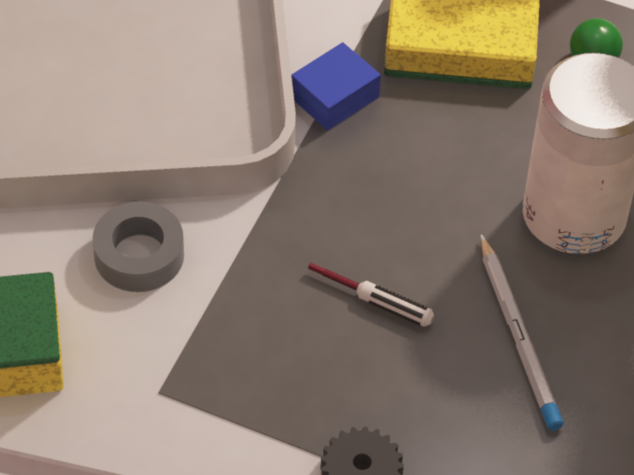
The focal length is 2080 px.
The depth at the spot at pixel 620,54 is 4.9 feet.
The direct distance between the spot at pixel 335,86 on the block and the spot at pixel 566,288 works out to 0.7 feet.
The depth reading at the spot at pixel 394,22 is 4.9 feet.
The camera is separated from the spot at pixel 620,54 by 4.9 feet.
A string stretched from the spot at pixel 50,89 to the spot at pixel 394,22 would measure 0.8 feet.
